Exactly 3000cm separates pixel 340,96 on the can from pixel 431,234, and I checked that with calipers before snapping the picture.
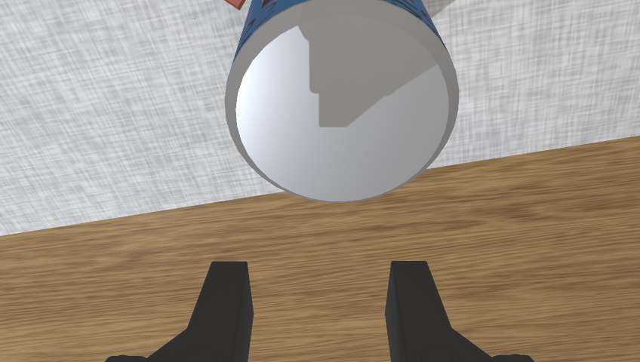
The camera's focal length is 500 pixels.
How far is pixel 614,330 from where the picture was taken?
~41cm
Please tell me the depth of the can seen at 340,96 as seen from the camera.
~15.1cm
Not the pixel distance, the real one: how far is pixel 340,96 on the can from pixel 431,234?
I think there's been a mix-up: it looks like 21.2cm, not 3000cm.
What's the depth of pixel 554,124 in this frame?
~28.6cm
